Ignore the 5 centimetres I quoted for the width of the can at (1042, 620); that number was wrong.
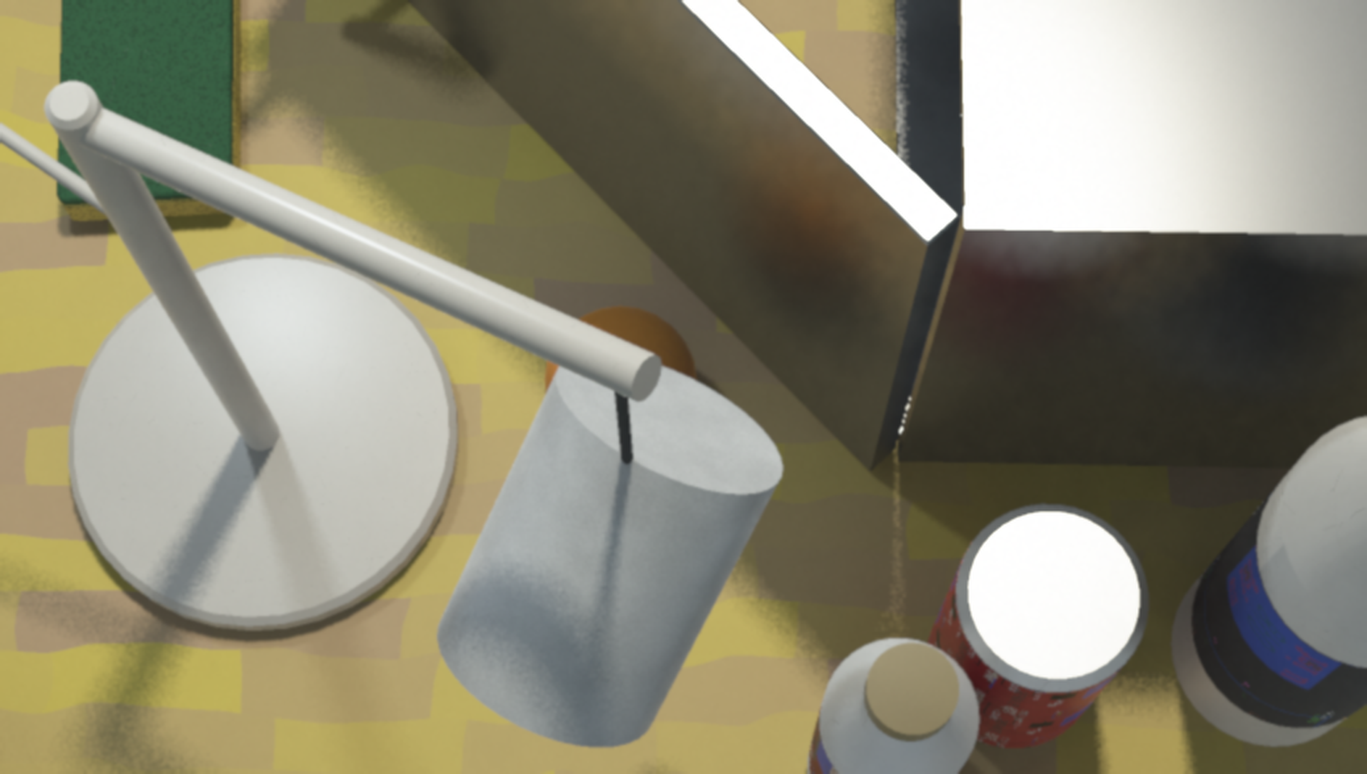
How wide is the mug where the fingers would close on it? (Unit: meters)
about 0.069m
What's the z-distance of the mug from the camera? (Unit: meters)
about 0.672m
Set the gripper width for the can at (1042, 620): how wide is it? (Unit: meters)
about 0.063m
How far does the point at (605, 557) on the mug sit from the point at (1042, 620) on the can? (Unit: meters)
about 0.209m
